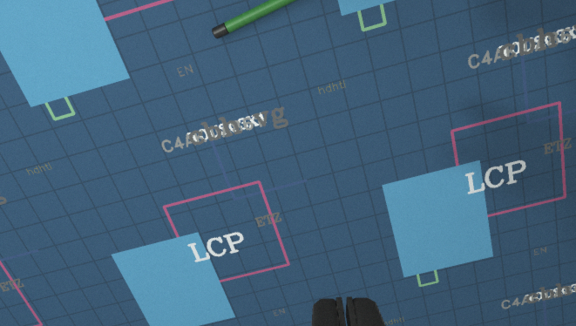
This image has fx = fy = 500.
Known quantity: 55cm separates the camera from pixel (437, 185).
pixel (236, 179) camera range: 54.4cm
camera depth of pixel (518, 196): 55.8cm
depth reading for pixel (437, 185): 55cm
